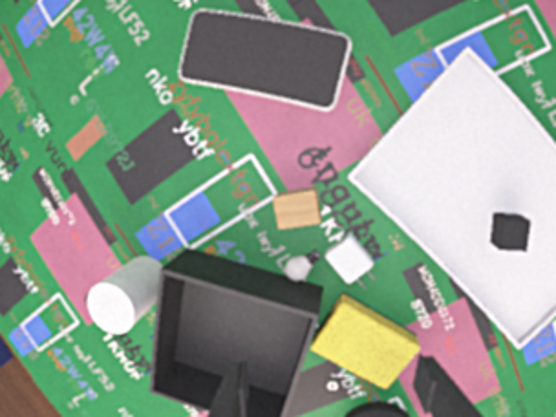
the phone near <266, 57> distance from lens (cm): 35.3
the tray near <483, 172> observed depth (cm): 34.4
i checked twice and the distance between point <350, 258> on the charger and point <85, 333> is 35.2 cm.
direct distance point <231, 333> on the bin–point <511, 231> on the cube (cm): 30.4
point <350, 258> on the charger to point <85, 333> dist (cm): 35.2
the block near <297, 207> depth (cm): 35.9
